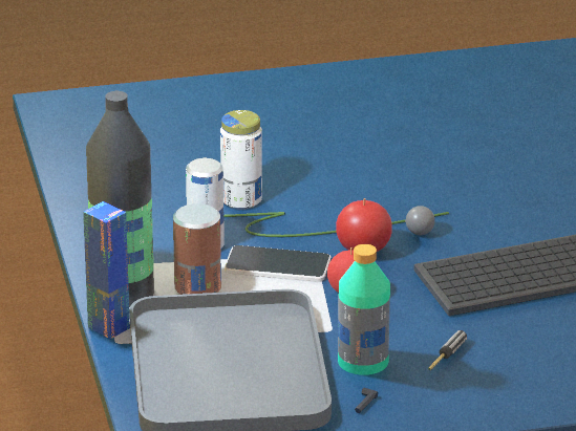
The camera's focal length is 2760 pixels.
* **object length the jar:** 15 centimeters
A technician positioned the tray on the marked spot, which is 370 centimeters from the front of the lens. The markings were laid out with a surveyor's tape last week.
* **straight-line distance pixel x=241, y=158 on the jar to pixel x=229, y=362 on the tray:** 42 centimeters
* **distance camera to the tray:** 370 centimeters
